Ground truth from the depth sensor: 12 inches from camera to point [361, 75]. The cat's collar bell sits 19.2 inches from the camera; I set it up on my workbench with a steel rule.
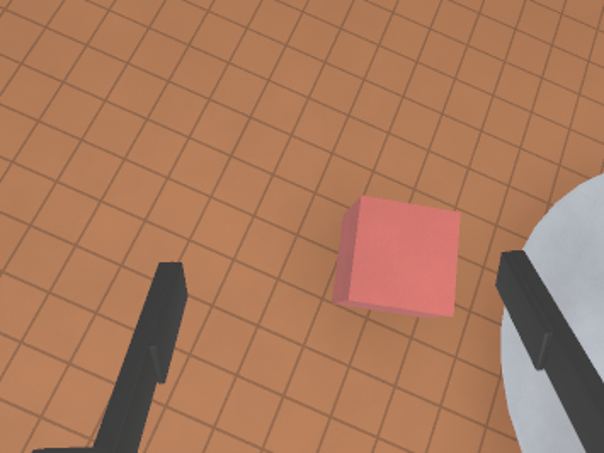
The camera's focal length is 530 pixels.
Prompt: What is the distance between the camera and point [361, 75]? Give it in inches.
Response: 12 inches.

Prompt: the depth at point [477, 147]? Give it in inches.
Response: 12 inches.

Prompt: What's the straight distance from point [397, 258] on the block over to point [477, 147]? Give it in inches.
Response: 4.2 inches.

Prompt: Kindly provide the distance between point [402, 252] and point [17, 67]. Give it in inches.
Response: 9 inches.

